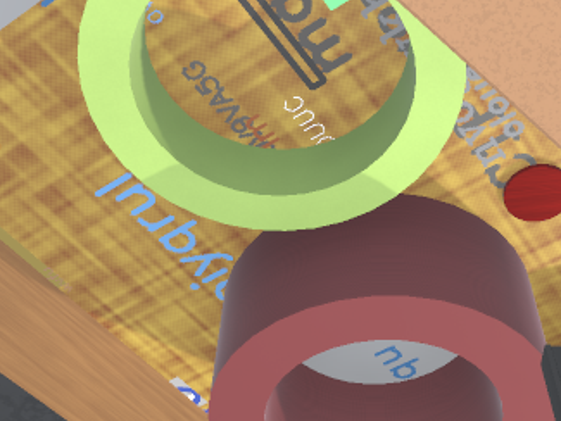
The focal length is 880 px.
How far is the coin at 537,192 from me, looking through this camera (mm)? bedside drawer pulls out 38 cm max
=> roughly 278 millimetres
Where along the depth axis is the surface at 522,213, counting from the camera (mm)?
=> roughly 283 millimetres
